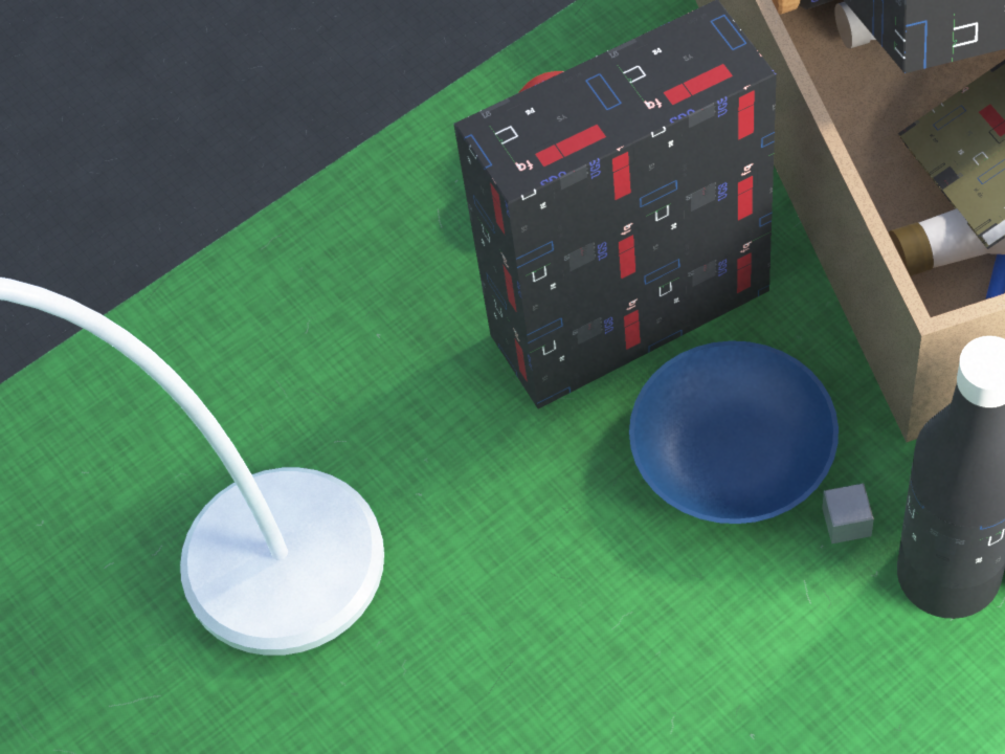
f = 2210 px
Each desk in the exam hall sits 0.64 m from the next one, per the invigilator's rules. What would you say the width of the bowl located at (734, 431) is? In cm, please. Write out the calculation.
Depth ≈ 128.6 cm
Edge pixels: (629, 432), (838, 432)
Span in pixels = 838 - 629 = 209 px
Actual span = depth * span in pixels / focal length = 128.6 * 209 / 2210 = 12.2 cm
